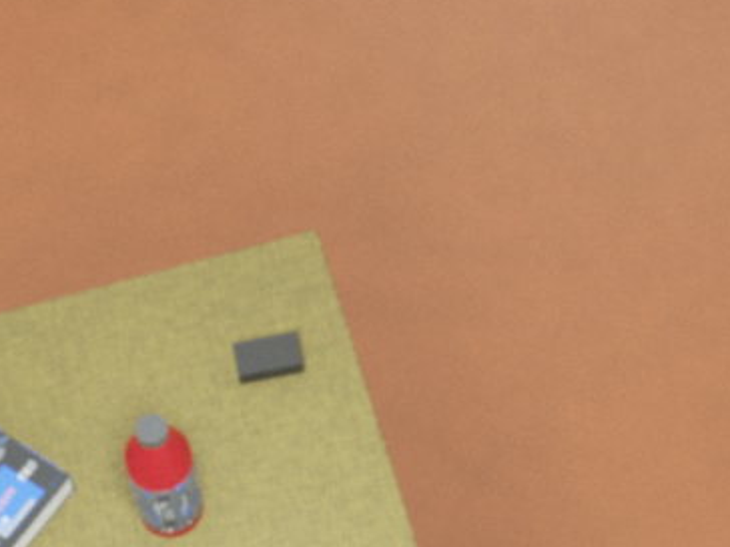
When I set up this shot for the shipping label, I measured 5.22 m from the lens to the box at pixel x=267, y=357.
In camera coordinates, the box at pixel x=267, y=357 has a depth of 5.22 m.
